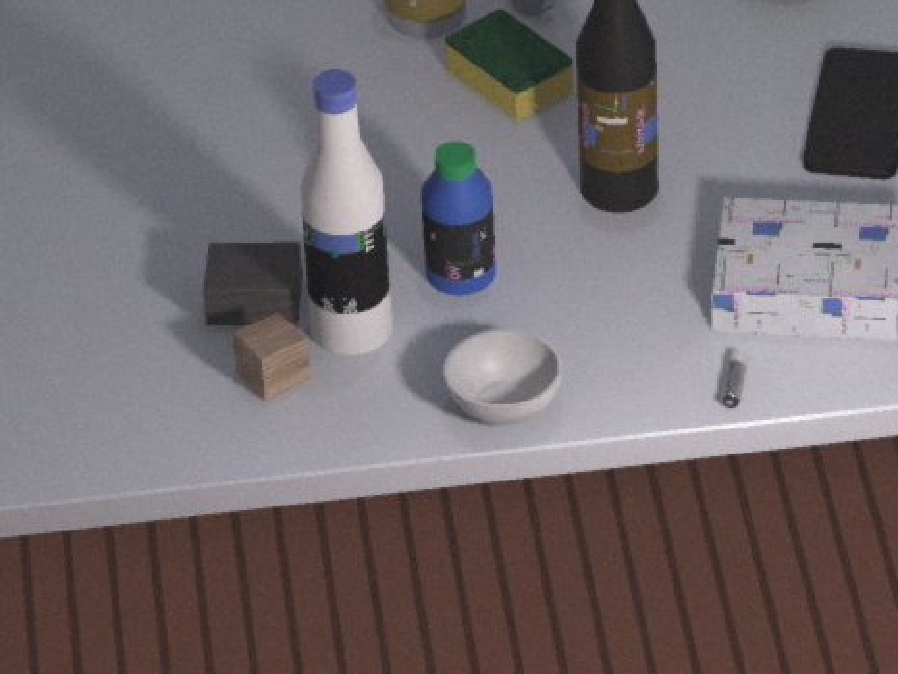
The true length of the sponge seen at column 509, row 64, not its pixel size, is 0.1 meters.
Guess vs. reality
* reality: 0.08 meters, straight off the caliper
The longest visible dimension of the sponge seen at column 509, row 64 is 0.08 meters.
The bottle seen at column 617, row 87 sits 2.88 meters from the camera.
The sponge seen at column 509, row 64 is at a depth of 3.01 meters.
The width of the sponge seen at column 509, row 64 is 0.05 meters.
